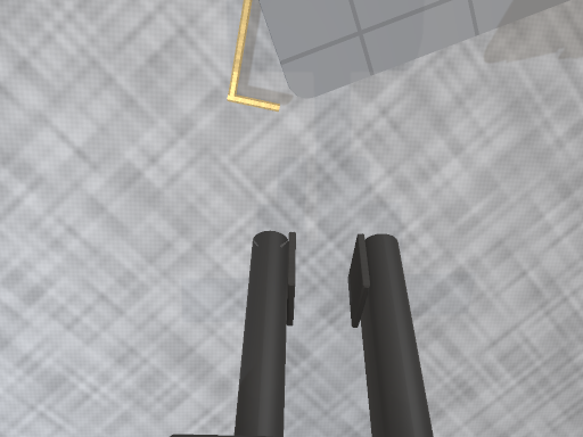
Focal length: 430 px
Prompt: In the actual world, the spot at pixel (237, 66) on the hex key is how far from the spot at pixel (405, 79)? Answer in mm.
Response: 73

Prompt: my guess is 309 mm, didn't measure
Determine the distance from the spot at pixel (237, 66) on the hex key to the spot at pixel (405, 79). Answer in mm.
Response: 73

